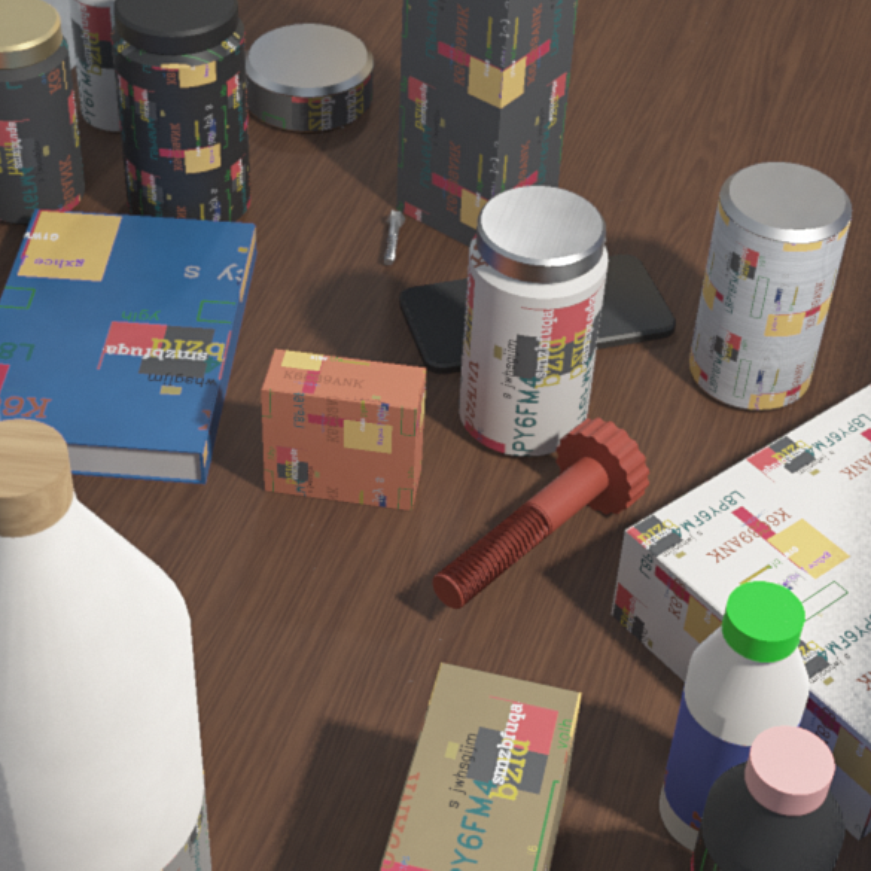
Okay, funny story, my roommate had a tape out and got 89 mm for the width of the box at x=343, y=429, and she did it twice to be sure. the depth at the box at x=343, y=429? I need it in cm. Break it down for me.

True size: about 8.9 cm (given)
Opposite edges: (263, 419), (421, 439)
Size in pixels = sqrt((421 - 263)^2 + (439 - 419)^2) = 159 px
Focal length: about 1750 px
Distance = focal length * true size / size in pixels = 1750 * 8.9 / 159 = 98.0 cm
